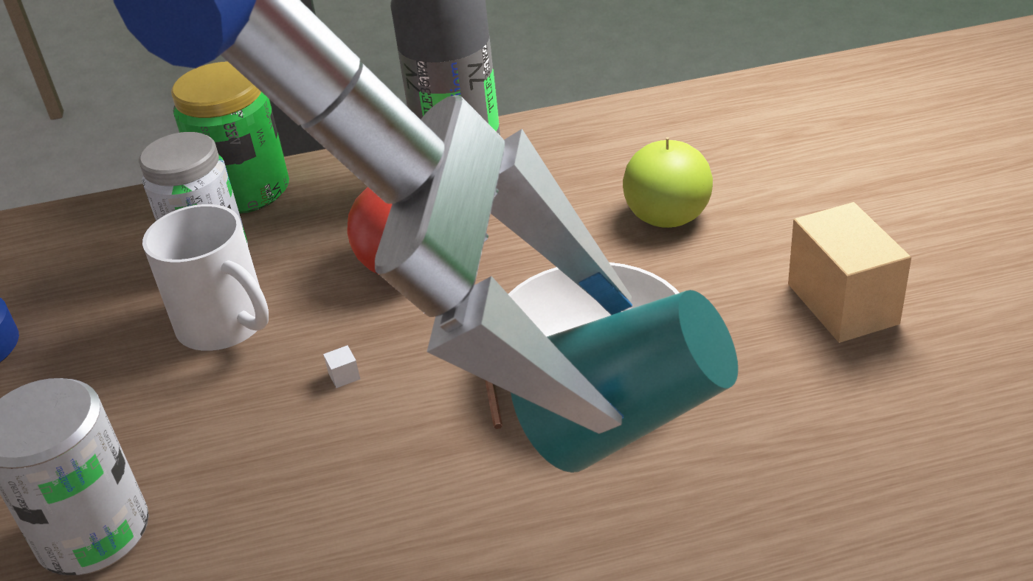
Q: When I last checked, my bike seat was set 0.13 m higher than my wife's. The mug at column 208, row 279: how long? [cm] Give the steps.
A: Distance ≈ 88.0 cm
Edge pixels: (183, 208), (229, 347)
Size in pixels = √((229 − 183)² + (347 − 208)²) = 146 px
Focal length ≈ 1130 px
True size = distance × size in pixels / focal length = 88.0 × 146 / 1130 = 11.4 cm
